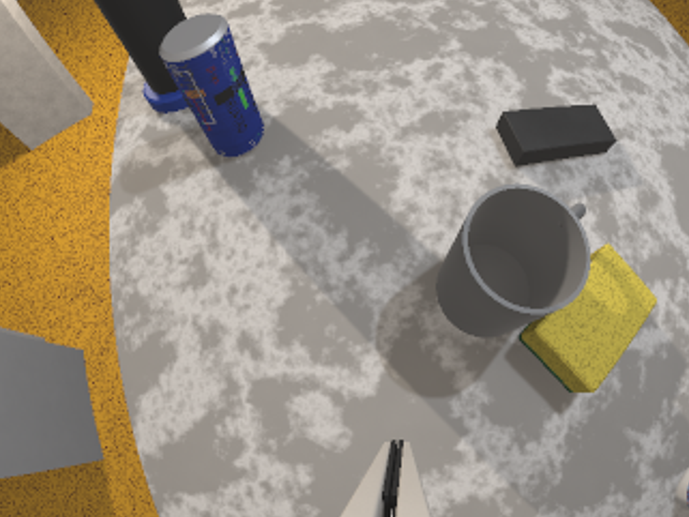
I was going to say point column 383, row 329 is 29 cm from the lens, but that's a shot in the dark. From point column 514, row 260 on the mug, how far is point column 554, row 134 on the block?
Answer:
13.2 cm
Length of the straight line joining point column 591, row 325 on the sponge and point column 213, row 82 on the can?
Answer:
33.1 cm
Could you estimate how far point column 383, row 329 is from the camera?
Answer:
28.8 cm
